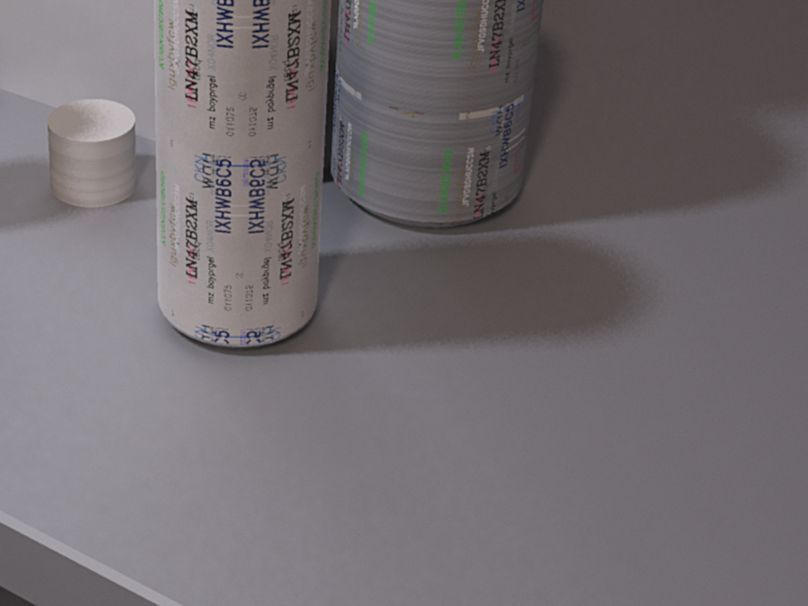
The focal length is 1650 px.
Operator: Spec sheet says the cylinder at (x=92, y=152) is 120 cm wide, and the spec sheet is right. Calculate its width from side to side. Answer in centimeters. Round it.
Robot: Roughly 3 cm. The 120 cm figure must have the wrong number or unit.
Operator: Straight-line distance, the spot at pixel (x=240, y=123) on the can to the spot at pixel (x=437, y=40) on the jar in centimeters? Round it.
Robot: About 10 cm, straight-line.
